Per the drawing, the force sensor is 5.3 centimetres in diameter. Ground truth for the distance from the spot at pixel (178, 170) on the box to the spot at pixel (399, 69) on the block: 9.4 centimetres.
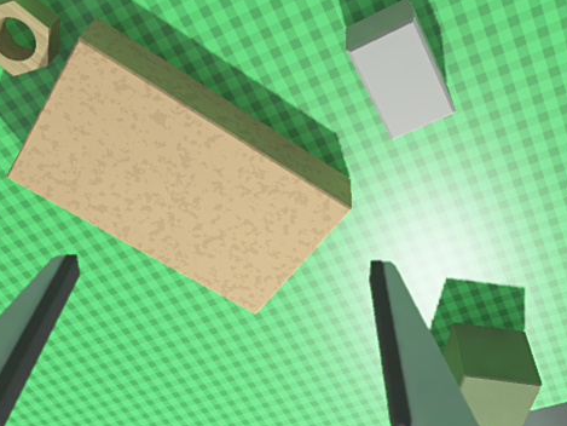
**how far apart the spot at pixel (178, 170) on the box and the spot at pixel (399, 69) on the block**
9.4 centimetres

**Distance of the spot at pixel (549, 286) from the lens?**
approx. 32.6 centimetres

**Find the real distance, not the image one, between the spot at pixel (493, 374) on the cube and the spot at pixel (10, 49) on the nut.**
approx. 24.8 centimetres

